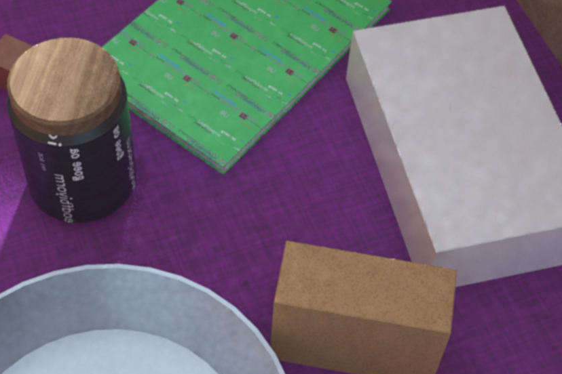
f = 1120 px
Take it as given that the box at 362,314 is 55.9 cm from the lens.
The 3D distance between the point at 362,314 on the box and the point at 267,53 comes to 23 cm.
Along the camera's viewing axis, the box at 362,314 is 55.9 cm out.
